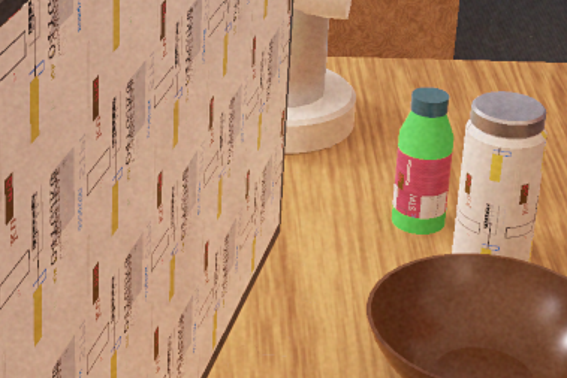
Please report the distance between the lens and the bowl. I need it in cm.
110.9 centimeters
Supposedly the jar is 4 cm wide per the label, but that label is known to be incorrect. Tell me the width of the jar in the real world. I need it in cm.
5.9 centimeters
